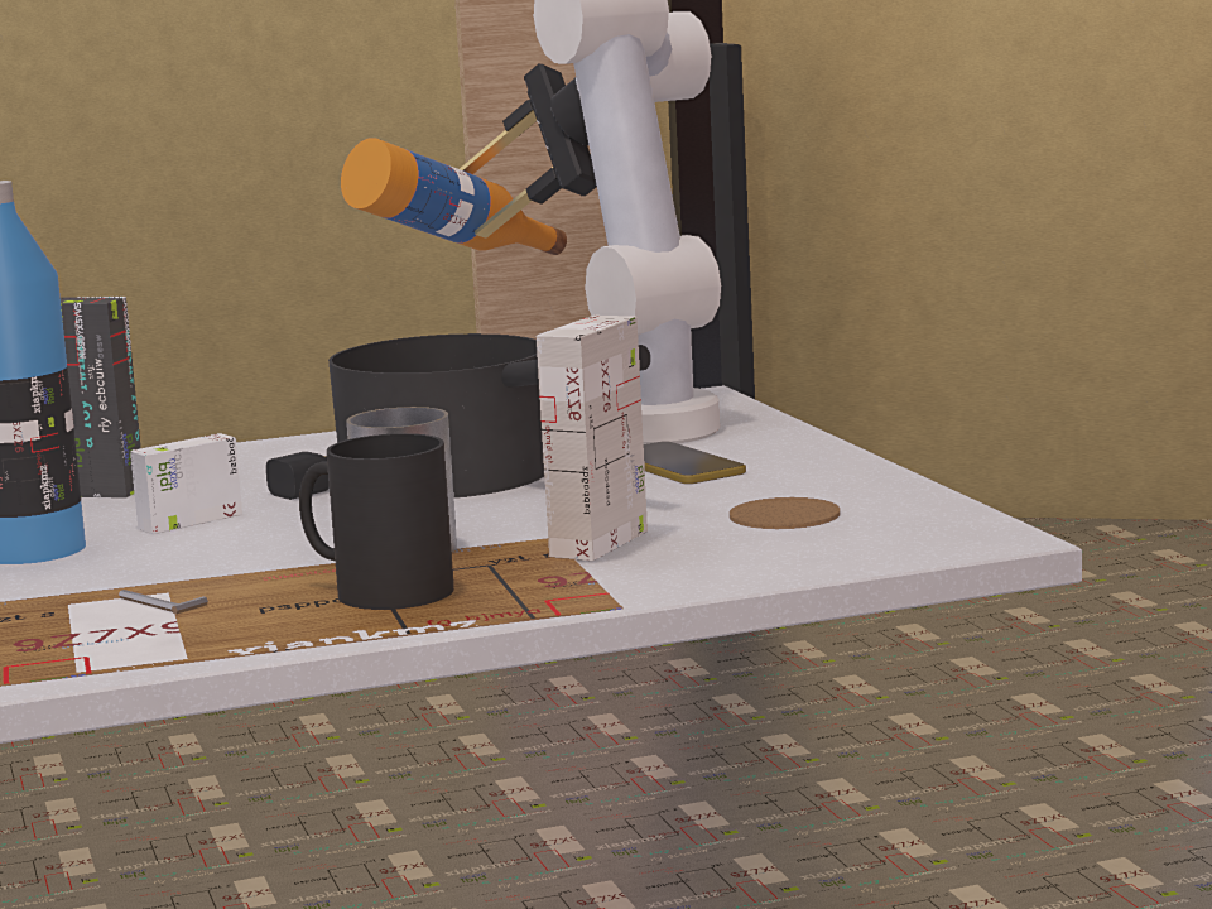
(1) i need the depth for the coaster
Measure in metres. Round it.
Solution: Looks like 1.9 meters.
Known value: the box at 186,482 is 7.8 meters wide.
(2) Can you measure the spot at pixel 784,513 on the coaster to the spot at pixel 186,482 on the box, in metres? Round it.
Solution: Straight line: 0.5 meters.
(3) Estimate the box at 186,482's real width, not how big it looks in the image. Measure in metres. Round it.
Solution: It looks closer to 0.1 meters, so I'd double-check that 7.8 meters.
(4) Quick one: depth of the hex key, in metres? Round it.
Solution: Maybe 1.8 meters.
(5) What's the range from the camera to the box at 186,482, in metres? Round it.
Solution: 2 meters or so.
